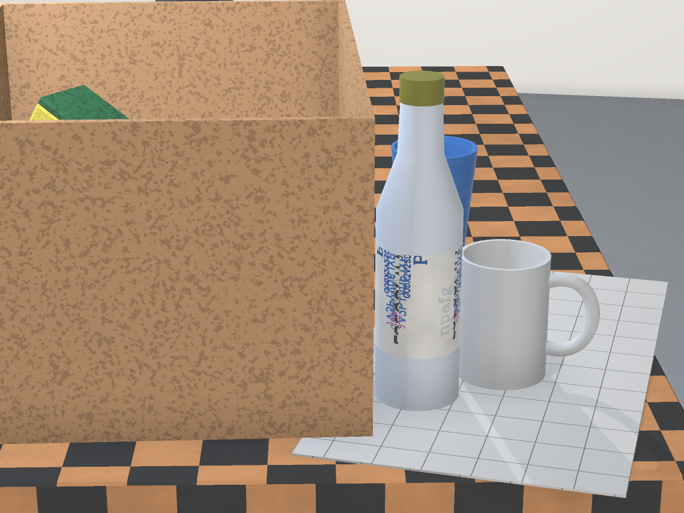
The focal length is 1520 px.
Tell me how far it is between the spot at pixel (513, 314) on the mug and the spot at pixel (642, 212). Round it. Approx. 96 inches.
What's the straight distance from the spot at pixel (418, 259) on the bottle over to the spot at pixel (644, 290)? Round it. Approx. 13 inches.
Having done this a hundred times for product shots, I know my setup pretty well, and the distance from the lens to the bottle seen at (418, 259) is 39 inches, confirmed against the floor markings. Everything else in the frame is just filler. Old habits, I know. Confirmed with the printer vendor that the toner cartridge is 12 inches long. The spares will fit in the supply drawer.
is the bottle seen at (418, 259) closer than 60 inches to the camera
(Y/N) Y.
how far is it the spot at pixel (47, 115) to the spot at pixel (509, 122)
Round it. Approx. 29 inches.
